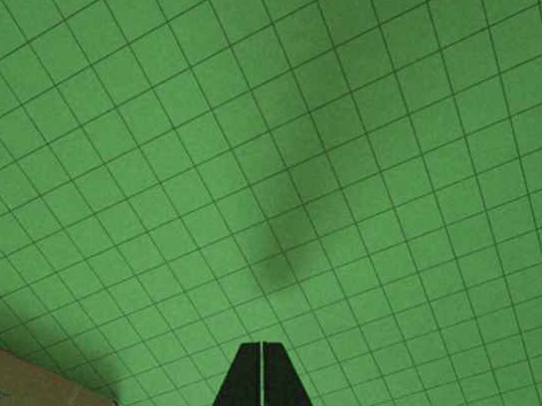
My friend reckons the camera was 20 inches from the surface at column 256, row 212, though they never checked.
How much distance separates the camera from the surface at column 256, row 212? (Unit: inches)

The distance between the lens and the surface at column 256, row 212 is 5.4 inches.

